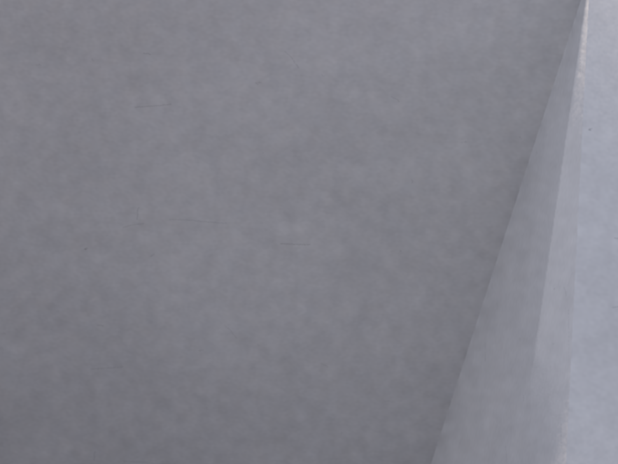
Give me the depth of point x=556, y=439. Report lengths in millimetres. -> 363
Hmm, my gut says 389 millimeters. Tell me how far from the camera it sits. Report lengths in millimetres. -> 363
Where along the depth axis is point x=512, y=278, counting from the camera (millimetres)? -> 432
